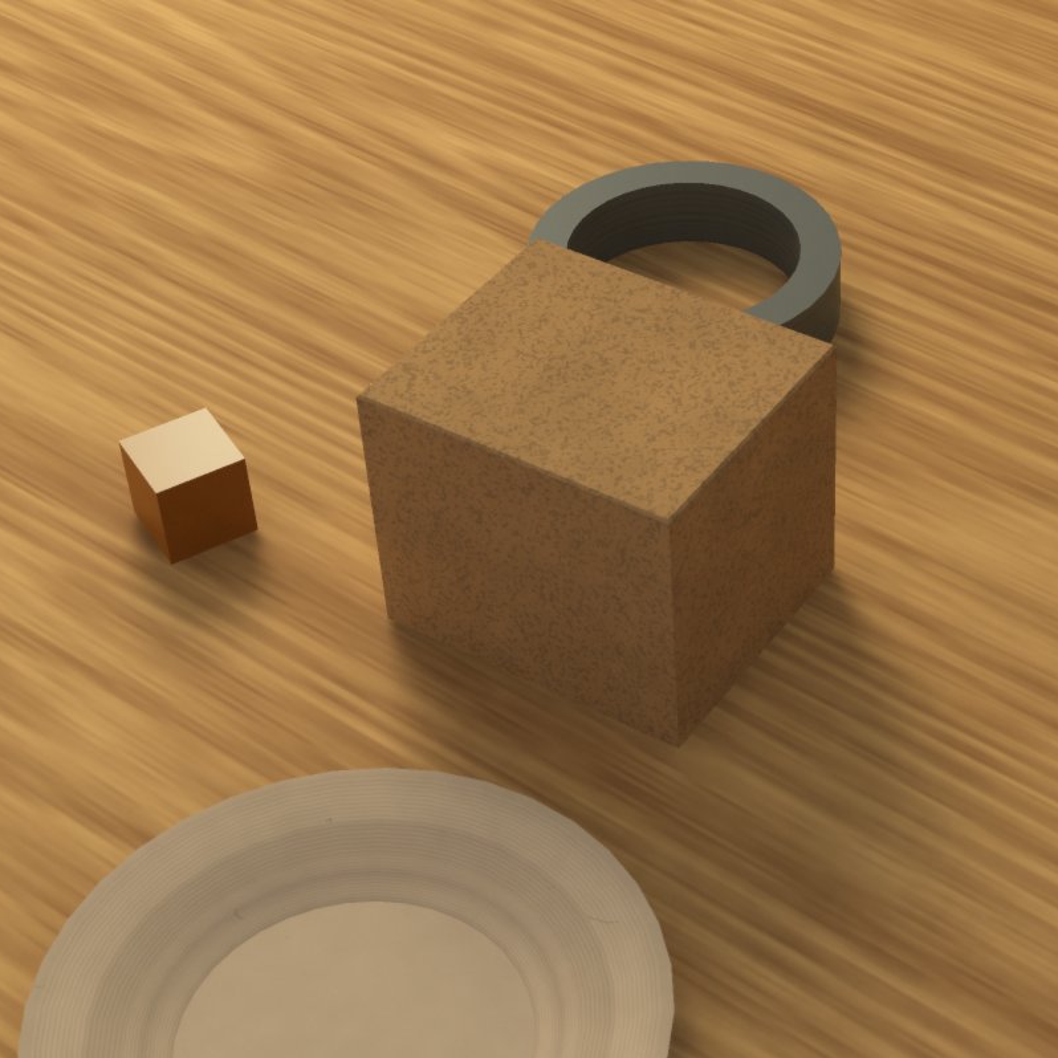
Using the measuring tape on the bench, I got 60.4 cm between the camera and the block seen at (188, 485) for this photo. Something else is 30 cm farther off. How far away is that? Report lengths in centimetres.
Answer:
90.4 cm.
